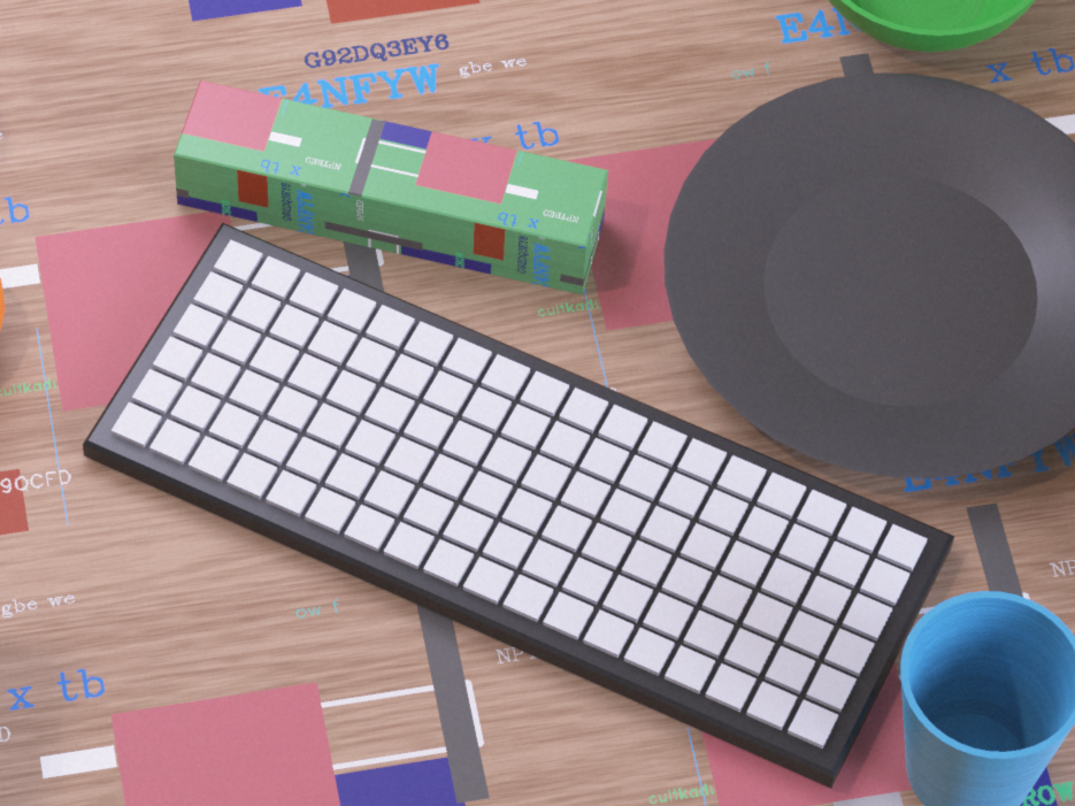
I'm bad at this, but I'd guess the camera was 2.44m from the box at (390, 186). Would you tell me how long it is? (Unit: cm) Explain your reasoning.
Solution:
Distance ≈ 189.5 cm
Endpoints: (179, 140), (599, 233)
Size in pixels = sqrt((599 - 179)^2 + (233 - 140)^2) = 430 px
Focal length ≈ 4260 px
Physical size = distance * size in pixels / focal length = 189.5 * 430 / 4260 = 19.1 cm
